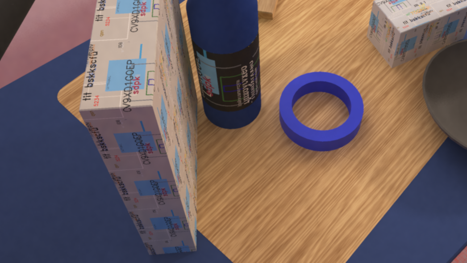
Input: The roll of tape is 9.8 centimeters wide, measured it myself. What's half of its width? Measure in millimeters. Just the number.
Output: 49
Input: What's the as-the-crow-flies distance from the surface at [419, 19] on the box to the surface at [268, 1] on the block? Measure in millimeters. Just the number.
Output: 212
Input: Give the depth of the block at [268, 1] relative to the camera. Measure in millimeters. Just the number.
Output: 781
